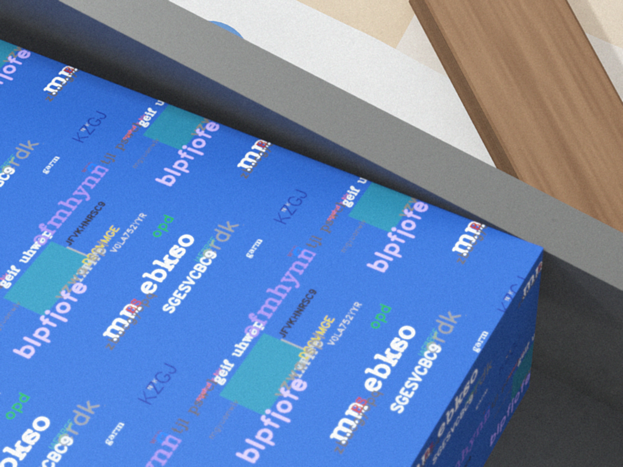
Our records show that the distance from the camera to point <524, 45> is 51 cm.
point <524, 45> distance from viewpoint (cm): 51
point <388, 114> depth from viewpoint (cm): 35.5
